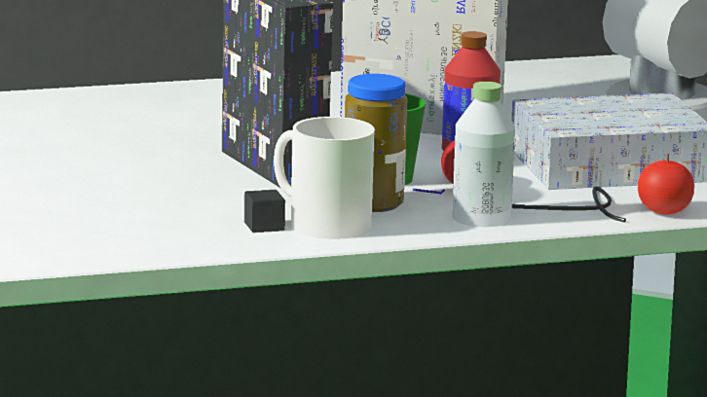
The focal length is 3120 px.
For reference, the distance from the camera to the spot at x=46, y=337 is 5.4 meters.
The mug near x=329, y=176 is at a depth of 4.5 meters.
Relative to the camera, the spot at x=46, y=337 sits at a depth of 5.4 meters.
